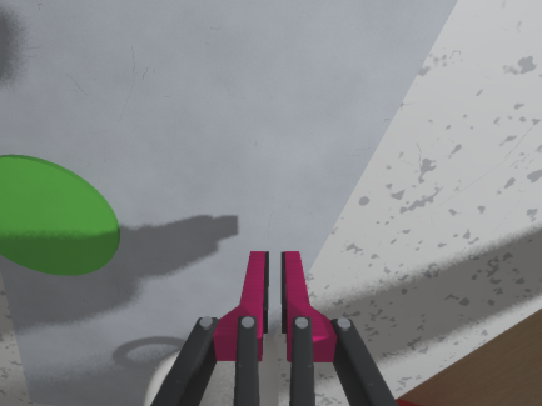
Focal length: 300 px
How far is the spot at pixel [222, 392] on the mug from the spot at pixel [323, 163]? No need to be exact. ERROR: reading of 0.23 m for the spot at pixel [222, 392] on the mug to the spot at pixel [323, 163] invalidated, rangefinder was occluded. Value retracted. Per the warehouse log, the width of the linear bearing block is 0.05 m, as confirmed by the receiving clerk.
Approx. 0.18 m
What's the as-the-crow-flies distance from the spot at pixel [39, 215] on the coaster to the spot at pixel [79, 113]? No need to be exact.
Approx. 0.08 m
